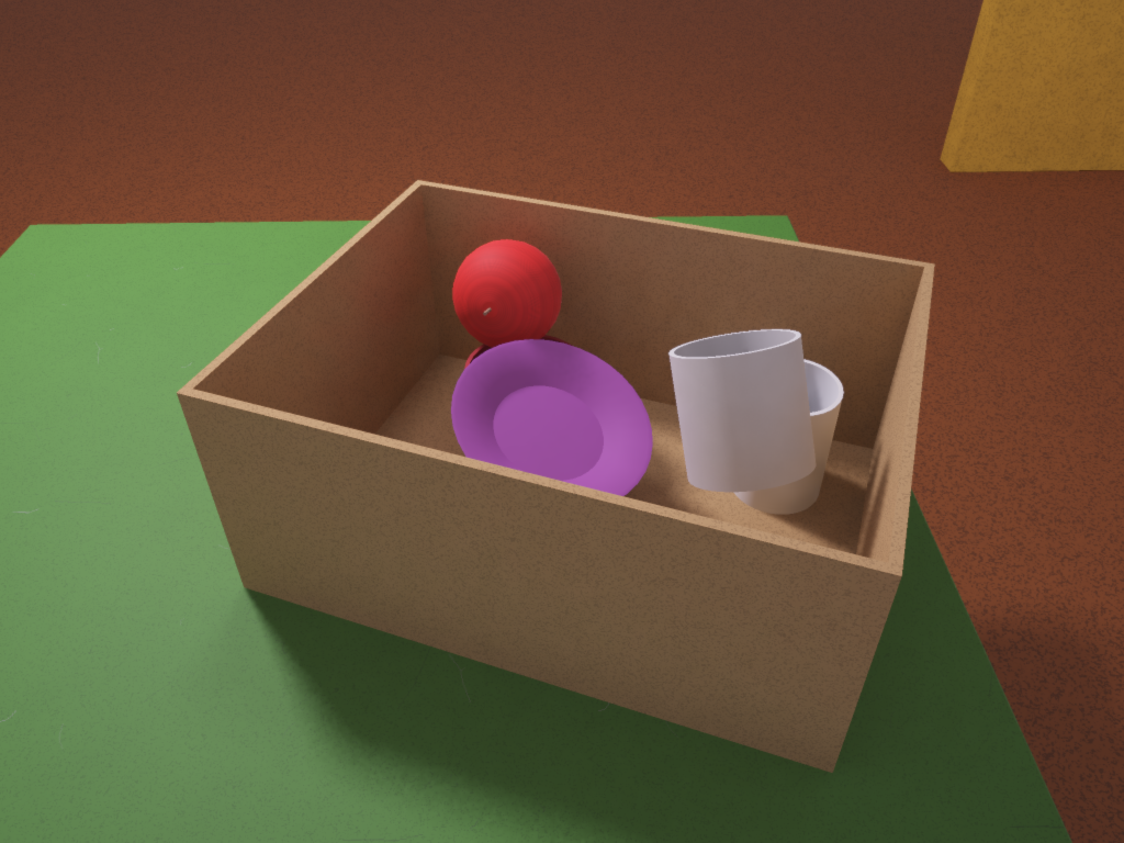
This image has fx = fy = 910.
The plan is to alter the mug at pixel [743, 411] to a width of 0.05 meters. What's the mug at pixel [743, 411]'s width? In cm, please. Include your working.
Depth ≈ 54.0 cm
Edge pixels: (679, 421), (808, 402)
Apparent size = √((808 − 679)² + (421 − 402)²) = 130 px
True size = depth × apparent size / focal length = 54.0 × 130 / 910 = 7.7 cm
